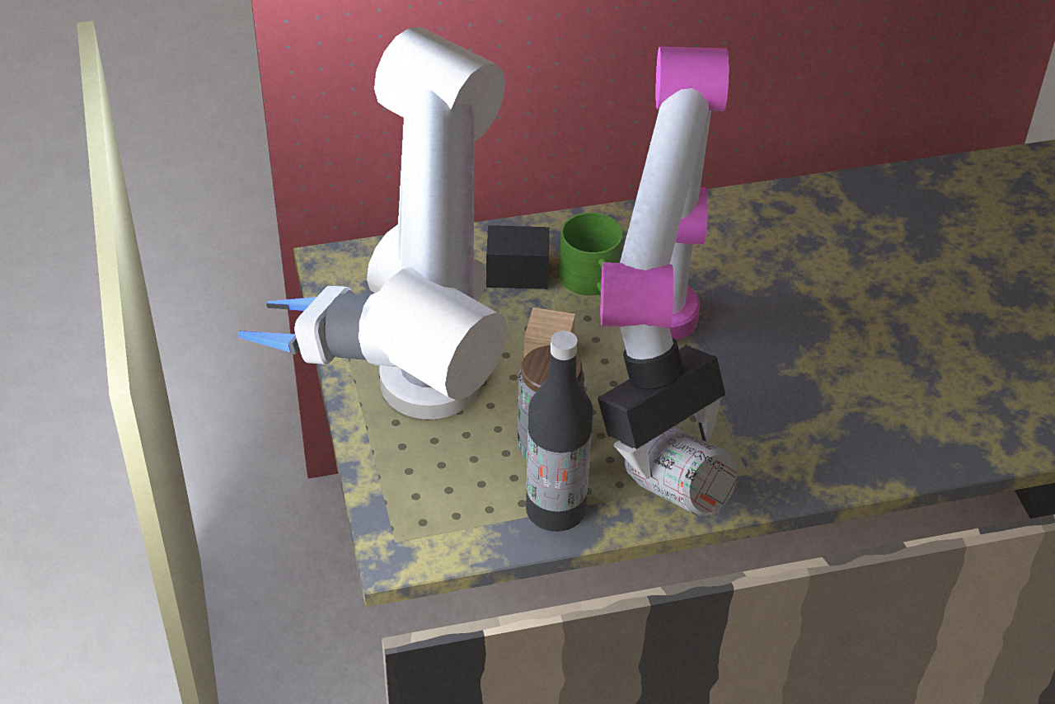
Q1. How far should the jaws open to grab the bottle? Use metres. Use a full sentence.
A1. Edge to edge, the bottle spans 0.07 m.

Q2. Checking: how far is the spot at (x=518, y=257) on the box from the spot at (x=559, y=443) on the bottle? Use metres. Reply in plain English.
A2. Straight-line distance, the spot at (x=518, y=257) on the box to the spot at (x=559, y=443) on the bottle: 0.45 m.

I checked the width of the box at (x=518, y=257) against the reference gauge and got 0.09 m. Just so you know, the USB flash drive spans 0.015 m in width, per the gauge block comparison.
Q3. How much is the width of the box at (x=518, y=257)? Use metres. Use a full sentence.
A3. The box at (x=518, y=257) has a width of 0.09 m.

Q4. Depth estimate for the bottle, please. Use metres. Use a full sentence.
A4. The bottle sits 2.07 m from the camera.

